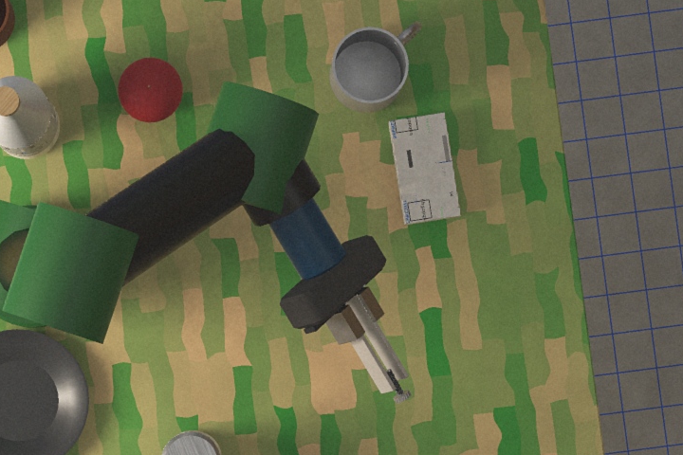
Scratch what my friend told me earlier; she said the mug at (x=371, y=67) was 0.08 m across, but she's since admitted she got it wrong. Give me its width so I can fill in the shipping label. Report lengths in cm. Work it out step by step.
Depth ≈ 335.2 cm
Opposite edges: (334, 50), (407, 72)
Apparent size = √((407 - 334)² + (72 - 50)²) = 76 px
Focal length ≈ 2930 px
True size = depth × apparent size / focal length = 335.2 × 76 / 2930 = 8.7 cm
